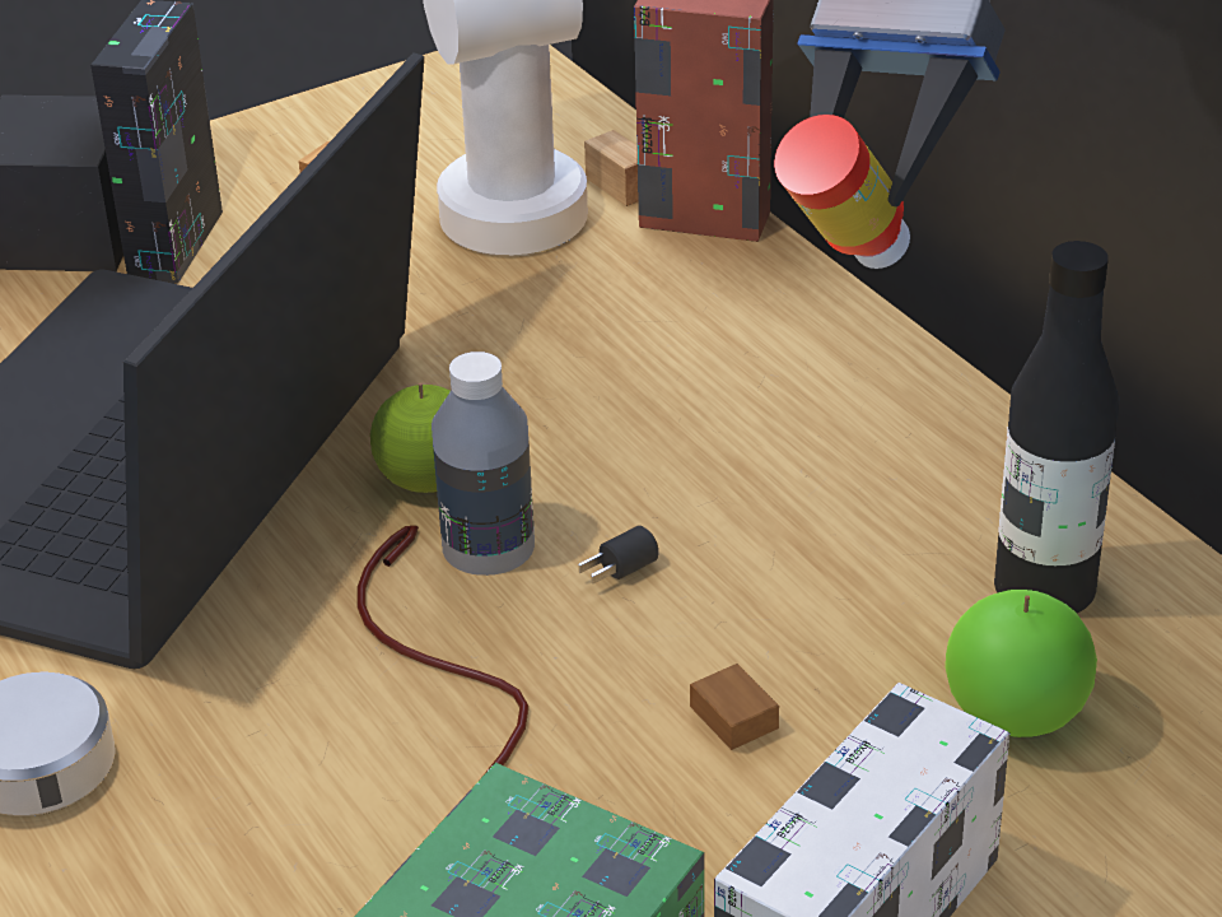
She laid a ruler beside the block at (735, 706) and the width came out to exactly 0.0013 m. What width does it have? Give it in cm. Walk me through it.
0.0013 m can't be right, so I'll go by the picture.
Depth ~ 136.1 cm
Opposite edges: (707, 677), (762, 735)
Size in pixels = sqrt((762 - 707)**2 + (735 - 677)**2) = 80 px
Focal length ~ 2450 px
Physical size = depth * size in pixels / focal length = 136.1 * 80 / 2450 = 4.4 cm
